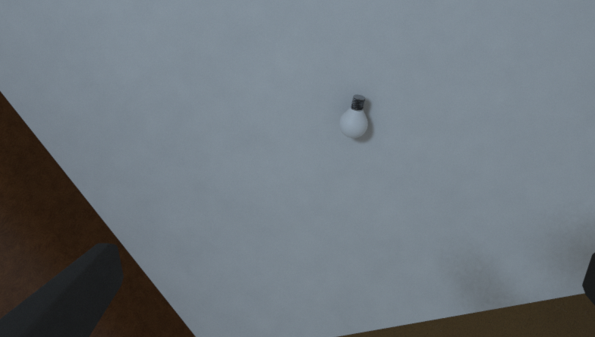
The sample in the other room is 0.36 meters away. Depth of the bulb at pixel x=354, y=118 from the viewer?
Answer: 0.394 meters
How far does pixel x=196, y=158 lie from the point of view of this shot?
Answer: 0.499 meters
